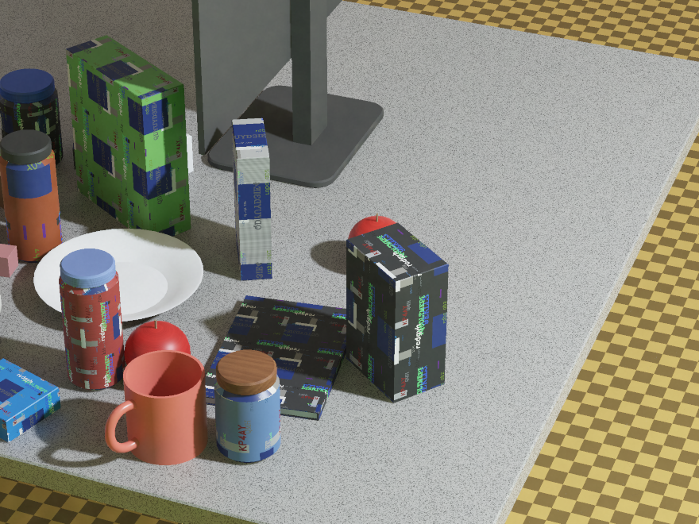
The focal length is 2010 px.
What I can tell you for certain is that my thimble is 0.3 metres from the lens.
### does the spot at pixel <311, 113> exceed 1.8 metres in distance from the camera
Yes.

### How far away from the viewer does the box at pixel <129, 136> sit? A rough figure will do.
2.3 metres.

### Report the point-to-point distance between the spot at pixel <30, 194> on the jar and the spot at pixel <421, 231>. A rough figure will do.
About 0.5 metres, straight-line.

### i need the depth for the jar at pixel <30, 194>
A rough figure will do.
Around 2.3 metres.

